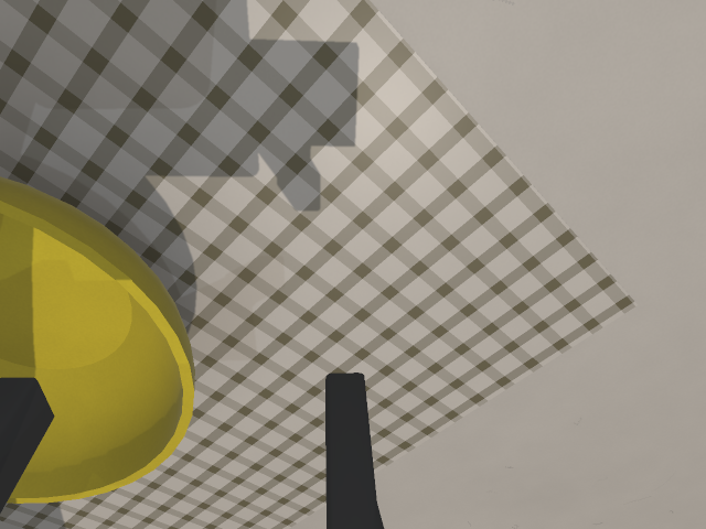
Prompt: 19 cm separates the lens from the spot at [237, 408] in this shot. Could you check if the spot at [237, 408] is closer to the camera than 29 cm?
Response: yep

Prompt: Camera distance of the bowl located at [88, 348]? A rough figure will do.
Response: 16 cm

